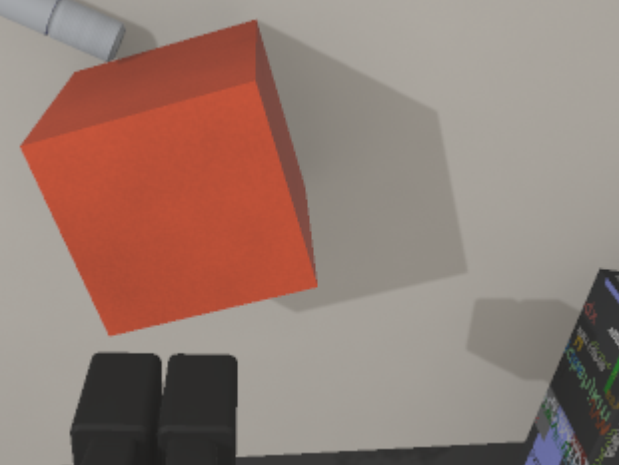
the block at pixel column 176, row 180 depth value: 13 cm.
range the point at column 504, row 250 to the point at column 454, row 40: 6 cm.
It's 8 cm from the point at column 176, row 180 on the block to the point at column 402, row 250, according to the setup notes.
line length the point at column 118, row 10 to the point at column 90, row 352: 10 cm.
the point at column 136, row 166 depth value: 13 cm.
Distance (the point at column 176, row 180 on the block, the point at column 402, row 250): 8 cm.
